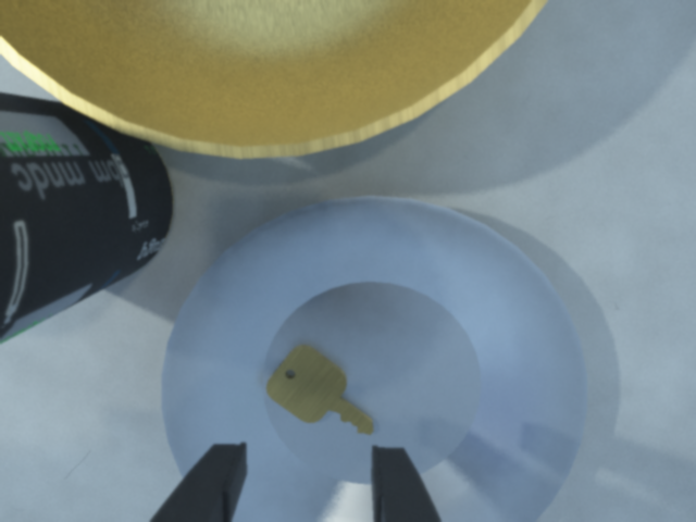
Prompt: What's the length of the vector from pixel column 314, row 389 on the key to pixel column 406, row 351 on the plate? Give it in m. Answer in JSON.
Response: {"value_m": 0.04}

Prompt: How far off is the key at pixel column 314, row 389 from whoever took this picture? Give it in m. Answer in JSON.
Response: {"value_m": 0.2}

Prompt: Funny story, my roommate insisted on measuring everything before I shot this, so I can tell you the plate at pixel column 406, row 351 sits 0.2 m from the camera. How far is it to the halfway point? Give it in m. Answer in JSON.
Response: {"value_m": 0.1}

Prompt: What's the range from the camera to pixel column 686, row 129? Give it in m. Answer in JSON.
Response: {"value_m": 0.18}

